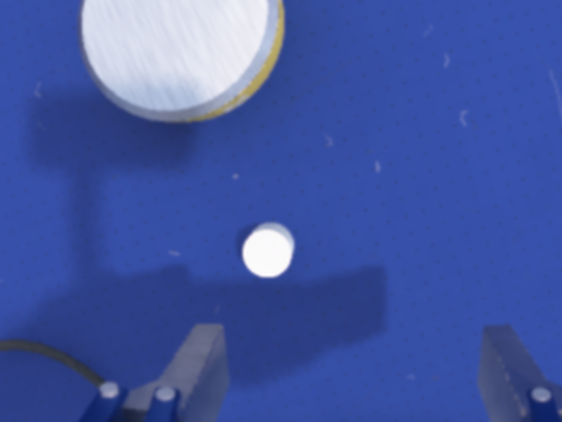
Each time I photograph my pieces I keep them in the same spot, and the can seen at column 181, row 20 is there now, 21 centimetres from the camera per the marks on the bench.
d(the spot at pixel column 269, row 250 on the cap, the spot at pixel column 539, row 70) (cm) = 15
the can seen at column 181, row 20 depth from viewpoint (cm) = 21
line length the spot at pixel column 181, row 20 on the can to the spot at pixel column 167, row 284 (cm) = 12
